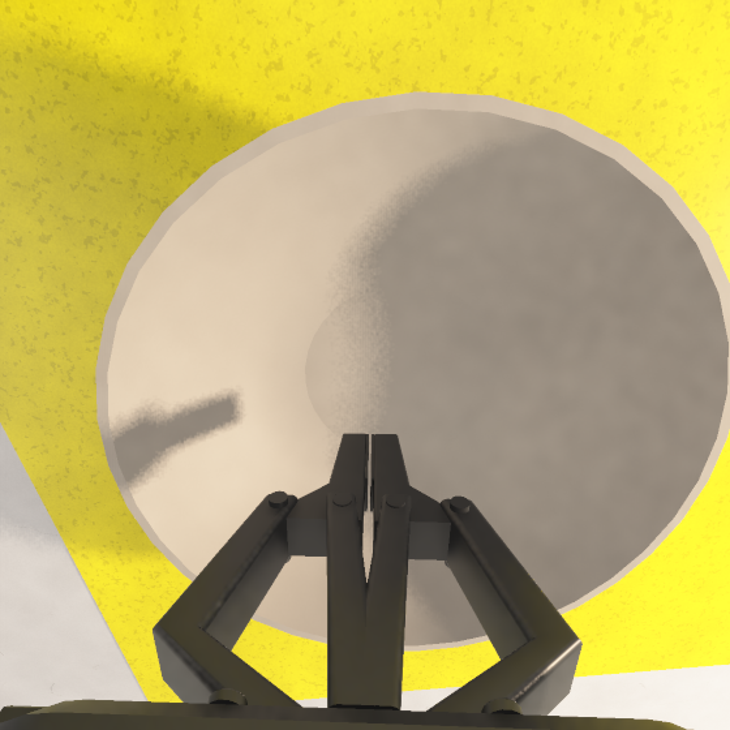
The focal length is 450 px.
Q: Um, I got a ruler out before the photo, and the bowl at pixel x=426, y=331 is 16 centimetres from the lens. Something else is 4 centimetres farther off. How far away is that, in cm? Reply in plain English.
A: That would be 20 centimetres.
